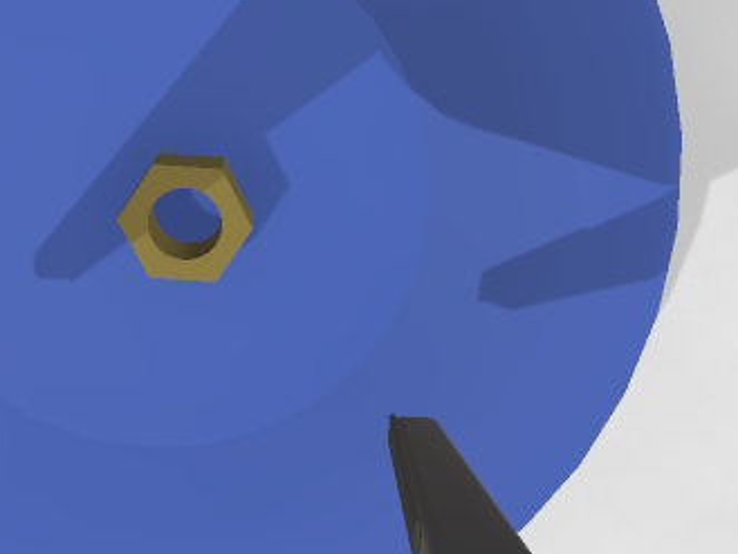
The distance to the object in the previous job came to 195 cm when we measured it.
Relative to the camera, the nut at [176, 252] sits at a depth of 16 cm.
